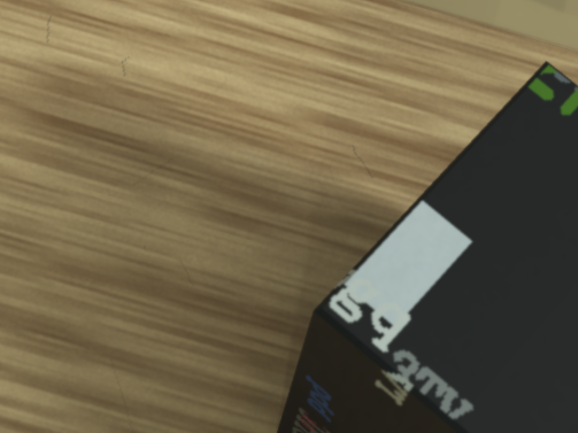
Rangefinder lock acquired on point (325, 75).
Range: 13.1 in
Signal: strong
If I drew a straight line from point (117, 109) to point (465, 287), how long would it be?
4.7 in

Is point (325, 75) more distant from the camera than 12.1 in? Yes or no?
yes

